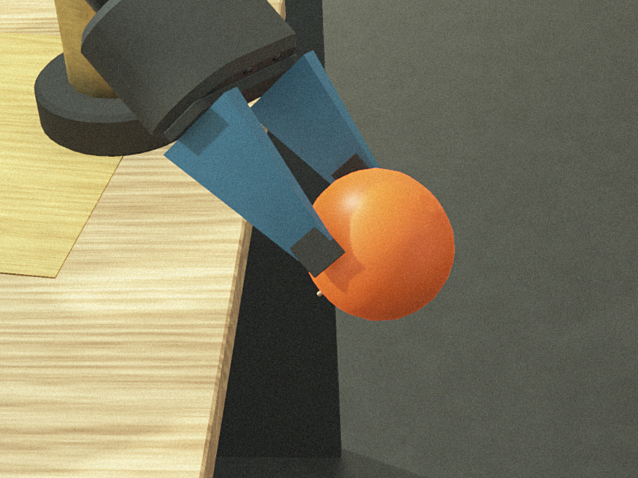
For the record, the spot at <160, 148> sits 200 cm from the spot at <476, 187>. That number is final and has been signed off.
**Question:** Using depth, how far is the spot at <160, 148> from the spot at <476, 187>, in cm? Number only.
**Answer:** 200

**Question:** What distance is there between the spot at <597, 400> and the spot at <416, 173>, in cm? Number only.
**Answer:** 86

